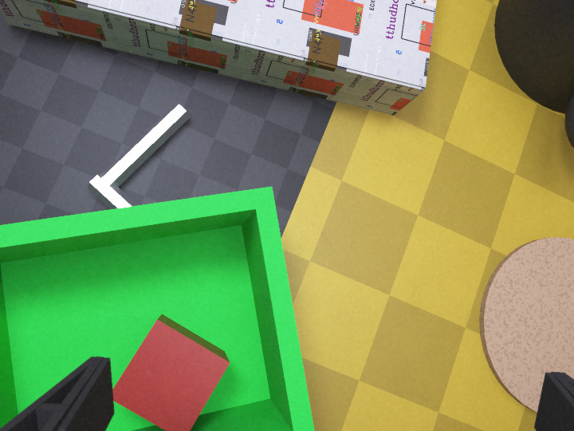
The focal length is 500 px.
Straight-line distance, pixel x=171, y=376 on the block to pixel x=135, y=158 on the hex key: 9 cm.
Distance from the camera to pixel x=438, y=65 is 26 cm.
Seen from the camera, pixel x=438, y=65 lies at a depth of 26 cm.
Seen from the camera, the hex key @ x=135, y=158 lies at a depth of 22 cm.
